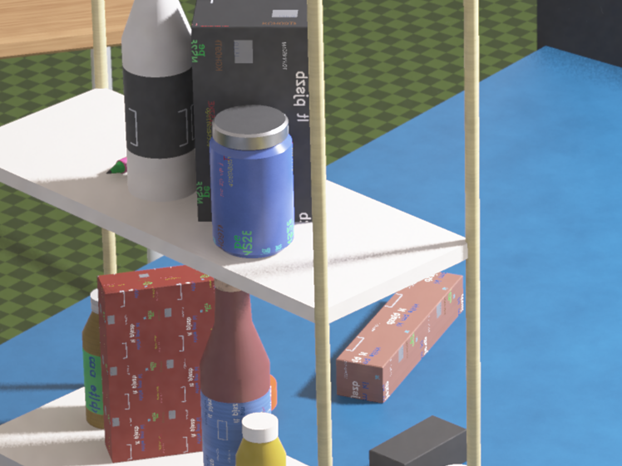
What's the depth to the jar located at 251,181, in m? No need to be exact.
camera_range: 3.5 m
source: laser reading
3.5 m
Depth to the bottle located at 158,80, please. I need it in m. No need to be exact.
3.6 m
